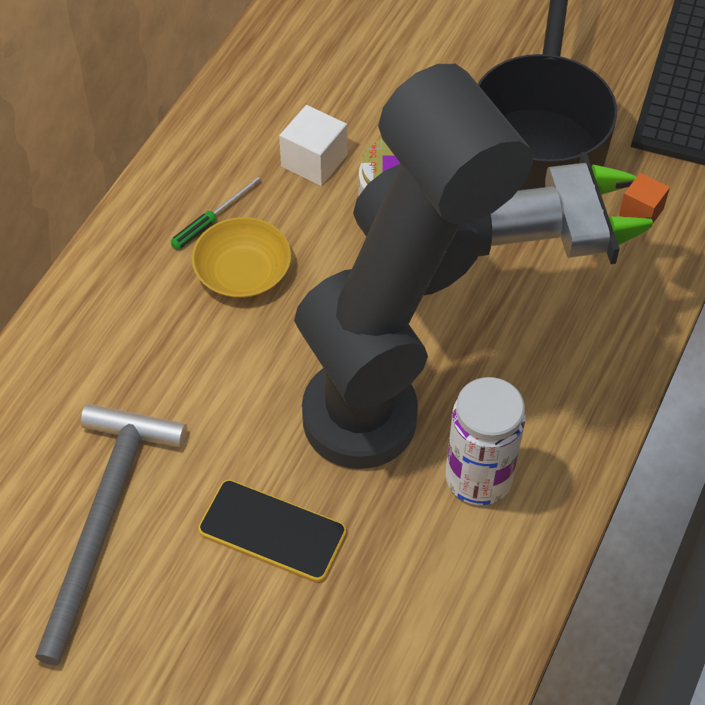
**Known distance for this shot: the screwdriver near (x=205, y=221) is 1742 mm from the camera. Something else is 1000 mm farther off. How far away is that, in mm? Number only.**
2742

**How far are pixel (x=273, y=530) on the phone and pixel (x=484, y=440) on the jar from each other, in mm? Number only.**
261

